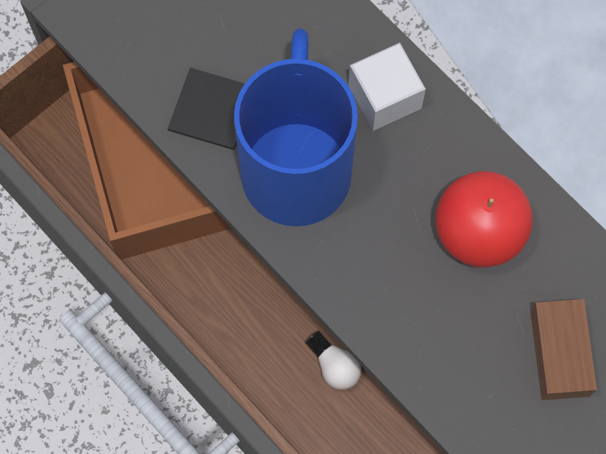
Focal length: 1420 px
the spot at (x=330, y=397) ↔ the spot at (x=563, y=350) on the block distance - 19 cm
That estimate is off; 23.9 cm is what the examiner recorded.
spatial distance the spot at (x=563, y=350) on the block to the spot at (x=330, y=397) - 23.9 cm
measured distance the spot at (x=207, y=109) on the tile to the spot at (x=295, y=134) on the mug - 7.6 cm
